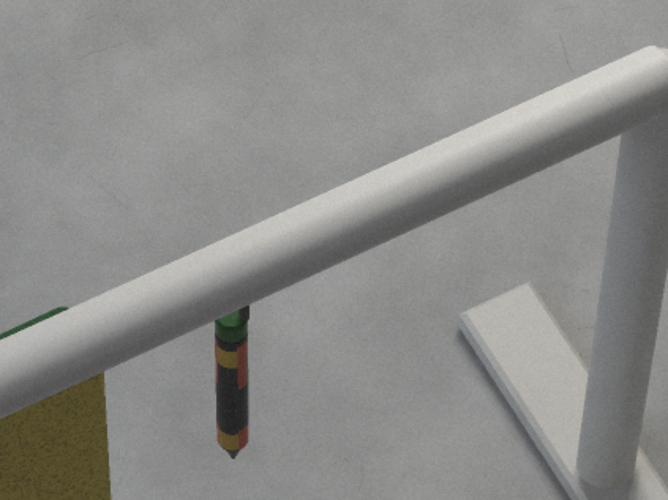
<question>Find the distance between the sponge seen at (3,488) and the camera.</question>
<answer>1.24 m</answer>
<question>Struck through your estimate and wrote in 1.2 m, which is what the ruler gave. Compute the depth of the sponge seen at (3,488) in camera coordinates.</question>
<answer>1.2 m</answer>
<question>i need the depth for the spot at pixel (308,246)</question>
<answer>1.17 m</answer>
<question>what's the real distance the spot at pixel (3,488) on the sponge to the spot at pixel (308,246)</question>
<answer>0.12 m</answer>
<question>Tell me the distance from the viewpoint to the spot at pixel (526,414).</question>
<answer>1.42 m</answer>
